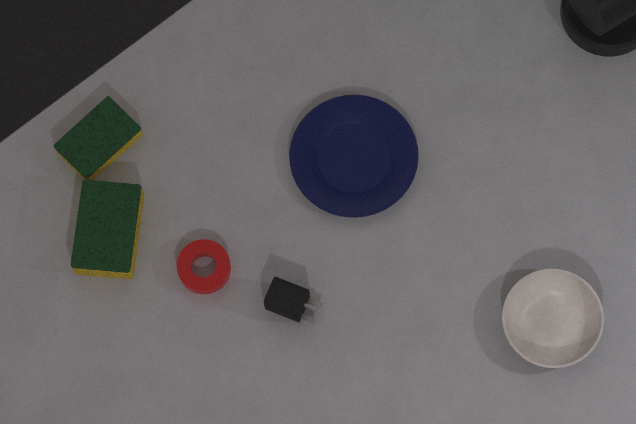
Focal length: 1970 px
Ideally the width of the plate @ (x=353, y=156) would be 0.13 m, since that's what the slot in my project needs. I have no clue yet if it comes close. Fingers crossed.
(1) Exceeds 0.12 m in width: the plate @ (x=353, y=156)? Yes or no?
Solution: yes
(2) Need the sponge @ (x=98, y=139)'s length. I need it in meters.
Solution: 0.1 m
